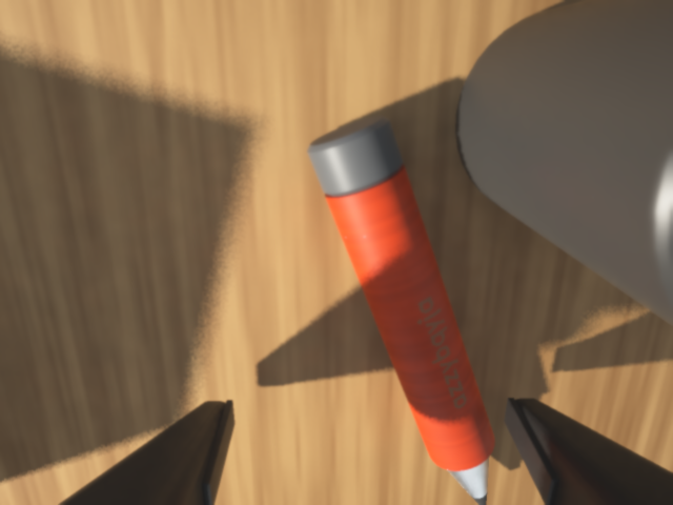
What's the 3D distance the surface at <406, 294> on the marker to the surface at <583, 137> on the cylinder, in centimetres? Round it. Approximately 5 cm.
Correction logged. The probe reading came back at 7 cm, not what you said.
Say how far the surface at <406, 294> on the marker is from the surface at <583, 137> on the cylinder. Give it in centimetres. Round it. It comes to 7 cm.
